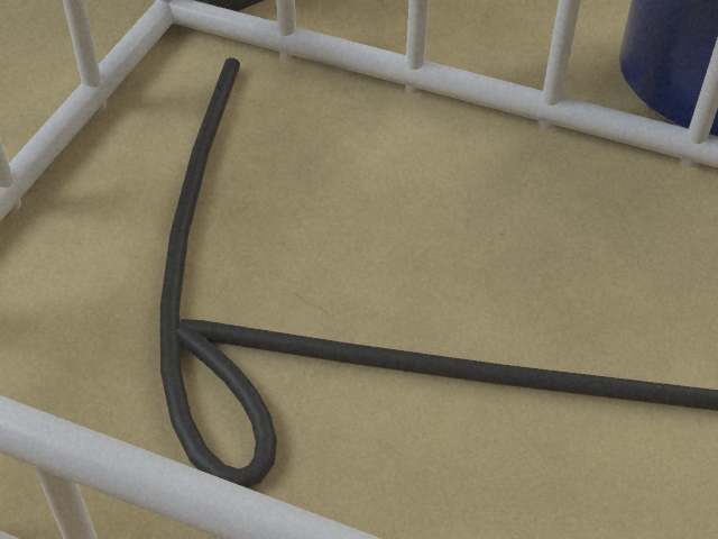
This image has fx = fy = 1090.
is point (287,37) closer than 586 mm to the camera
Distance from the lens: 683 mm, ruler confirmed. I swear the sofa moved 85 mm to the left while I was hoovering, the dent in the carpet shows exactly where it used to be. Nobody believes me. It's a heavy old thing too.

No.

